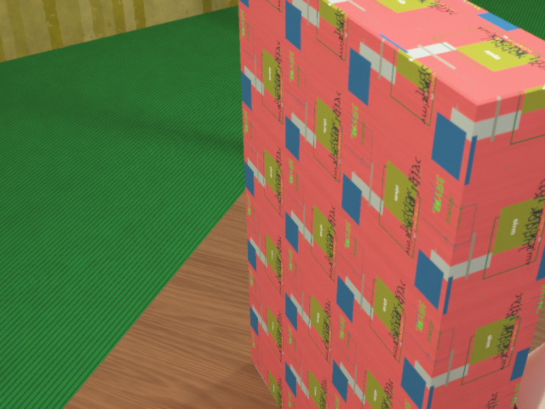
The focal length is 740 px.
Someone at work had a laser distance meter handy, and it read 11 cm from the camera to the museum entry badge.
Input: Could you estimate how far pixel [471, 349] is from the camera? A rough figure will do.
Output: 30 cm.
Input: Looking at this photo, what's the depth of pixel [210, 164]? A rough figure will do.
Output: 234 cm.
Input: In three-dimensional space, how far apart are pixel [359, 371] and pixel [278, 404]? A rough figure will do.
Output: 16 cm.
